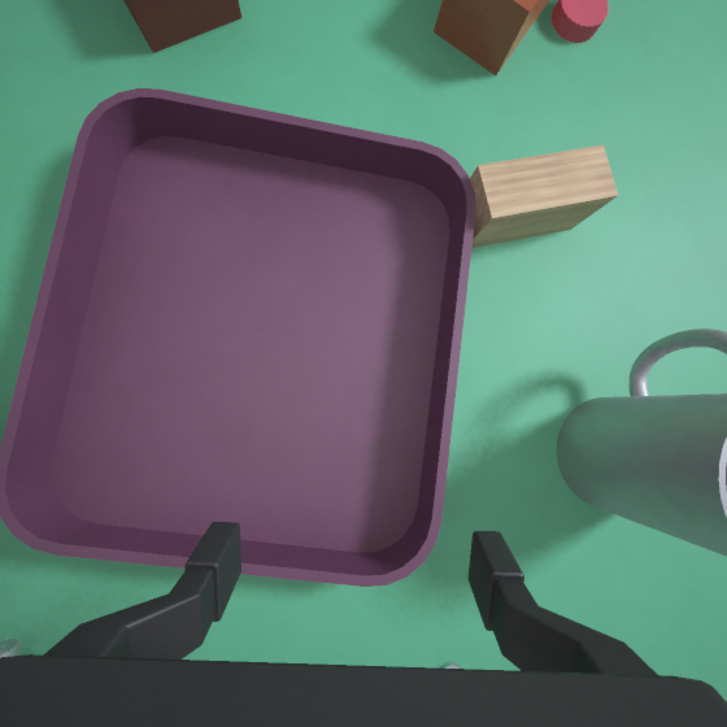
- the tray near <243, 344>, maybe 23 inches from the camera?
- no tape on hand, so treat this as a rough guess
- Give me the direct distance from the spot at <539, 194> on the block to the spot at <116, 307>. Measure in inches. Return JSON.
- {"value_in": 10.8}
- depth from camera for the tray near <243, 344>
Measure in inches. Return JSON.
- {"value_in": 10}
